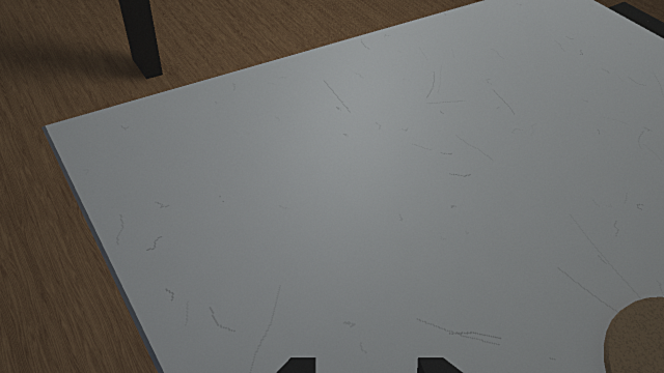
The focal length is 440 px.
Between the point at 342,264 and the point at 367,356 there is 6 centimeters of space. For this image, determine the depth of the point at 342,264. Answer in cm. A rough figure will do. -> 29 centimeters.
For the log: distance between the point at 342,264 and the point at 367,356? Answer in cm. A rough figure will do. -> That's given as 6 centimeters.
